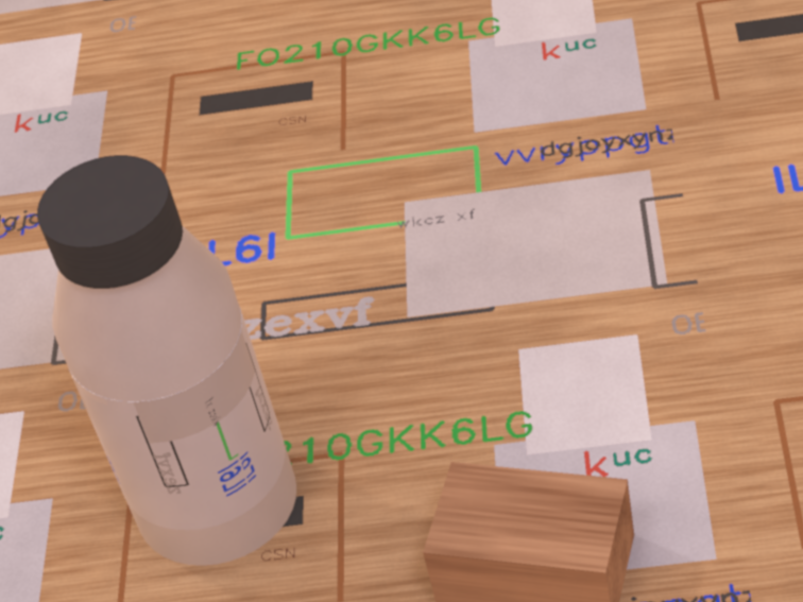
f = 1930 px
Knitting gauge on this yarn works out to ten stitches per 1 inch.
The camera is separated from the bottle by 17.3 inches.
